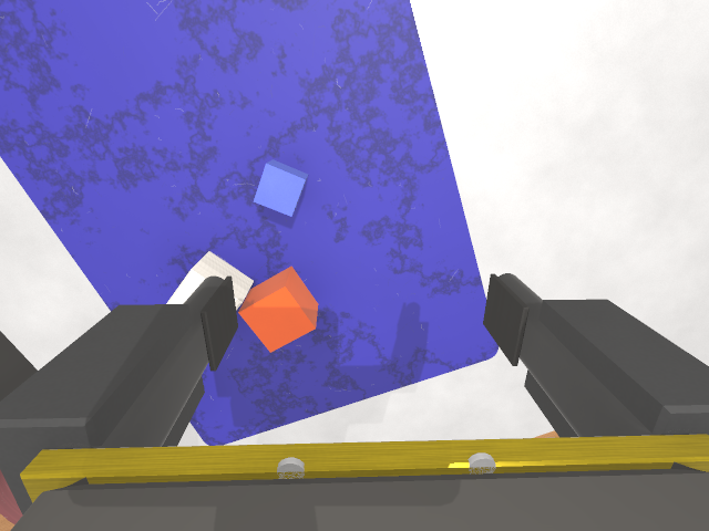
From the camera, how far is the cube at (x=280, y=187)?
I'd say 21.1 centimetres.
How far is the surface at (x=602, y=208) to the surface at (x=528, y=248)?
The distance is about 5.5 centimetres.
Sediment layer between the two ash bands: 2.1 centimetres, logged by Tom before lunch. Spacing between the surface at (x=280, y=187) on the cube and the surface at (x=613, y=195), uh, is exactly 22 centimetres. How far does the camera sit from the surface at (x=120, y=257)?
24.3 centimetres from the camera.
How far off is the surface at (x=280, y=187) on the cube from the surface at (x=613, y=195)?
Straight line: 22 centimetres.
